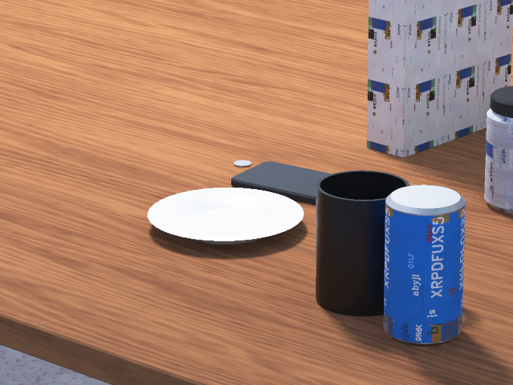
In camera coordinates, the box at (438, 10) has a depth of 232 centimeters.
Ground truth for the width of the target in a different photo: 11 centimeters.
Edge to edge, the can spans 7 centimeters.
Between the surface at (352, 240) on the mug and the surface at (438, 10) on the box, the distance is 48 centimeters.
